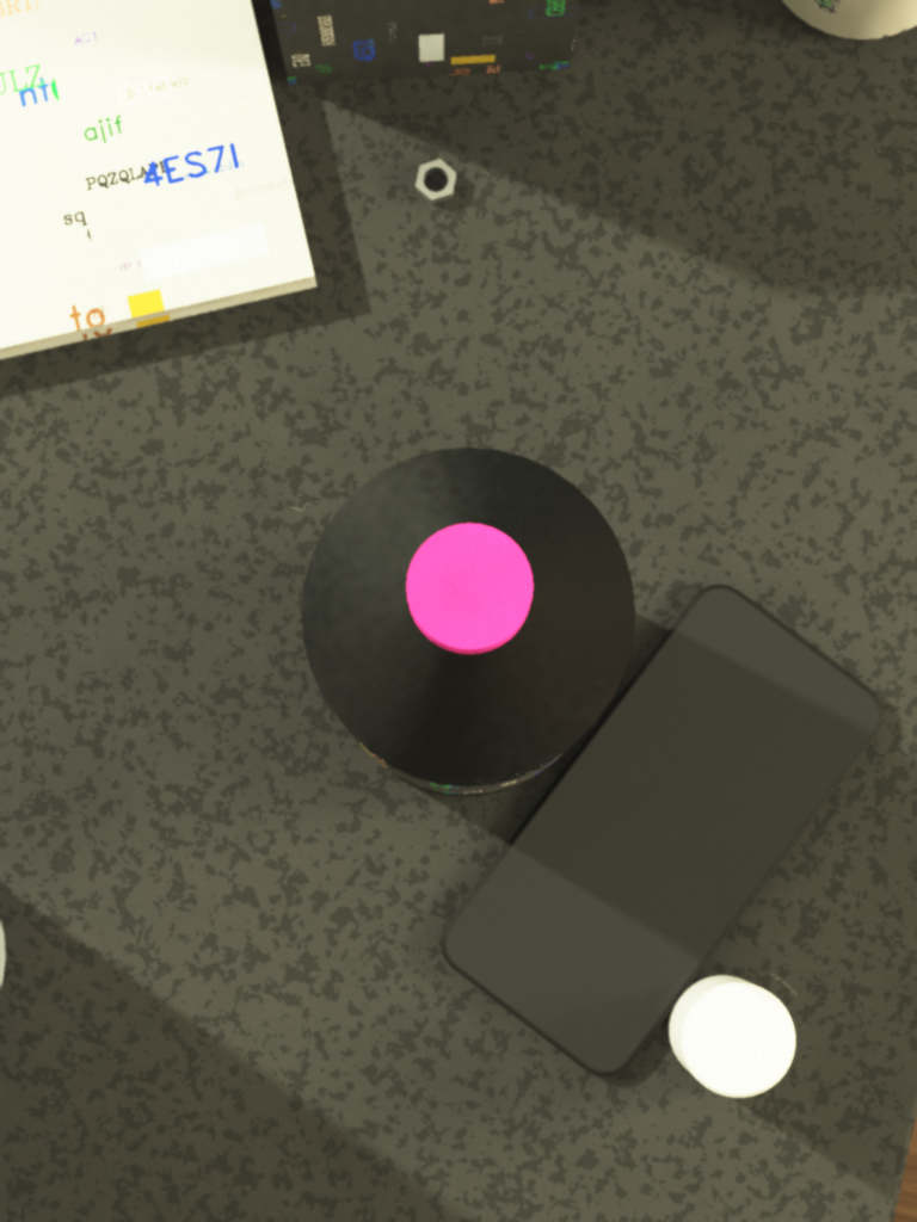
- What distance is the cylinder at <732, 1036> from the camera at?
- 936 millimeters
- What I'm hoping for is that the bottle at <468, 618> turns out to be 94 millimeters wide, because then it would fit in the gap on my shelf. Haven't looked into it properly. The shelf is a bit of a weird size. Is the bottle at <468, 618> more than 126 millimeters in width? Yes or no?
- No
